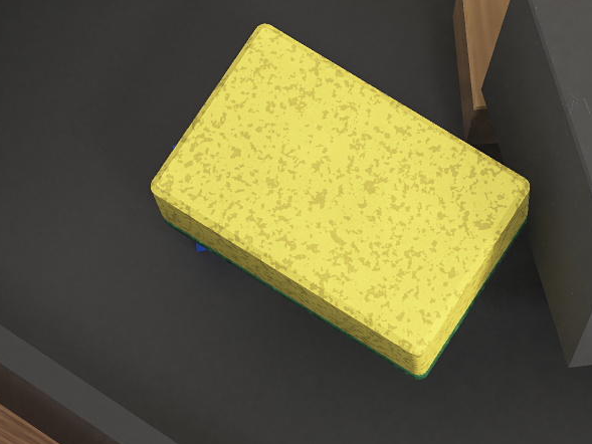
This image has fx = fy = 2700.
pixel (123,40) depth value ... 88.9 centimeters
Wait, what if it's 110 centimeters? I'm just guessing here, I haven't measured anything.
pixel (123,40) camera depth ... 88.9 centimeters
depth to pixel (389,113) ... 77.4 centimeters
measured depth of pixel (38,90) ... 88.6 centimeters
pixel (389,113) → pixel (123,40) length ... 14.6 centimeters
